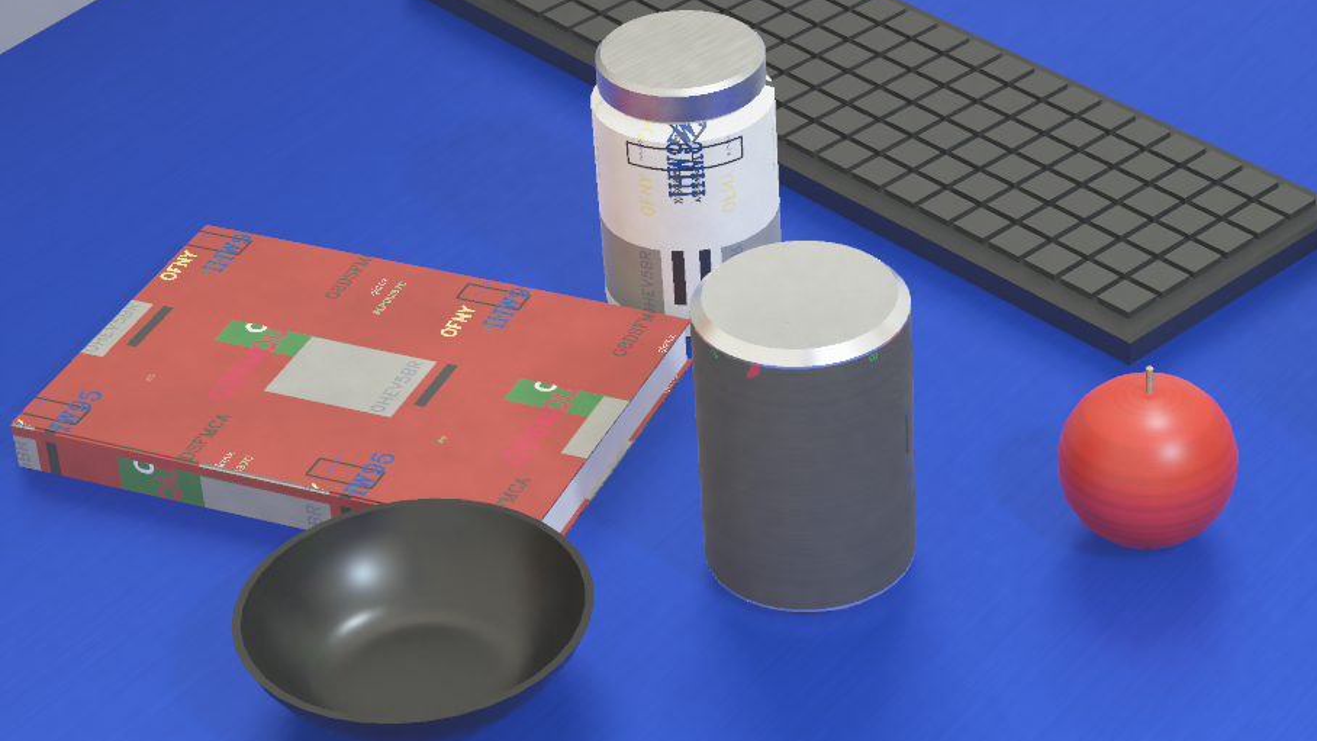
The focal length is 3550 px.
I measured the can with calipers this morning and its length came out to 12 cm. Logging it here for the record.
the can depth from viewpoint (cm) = 110
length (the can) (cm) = 12
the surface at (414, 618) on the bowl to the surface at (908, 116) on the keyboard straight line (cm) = 33
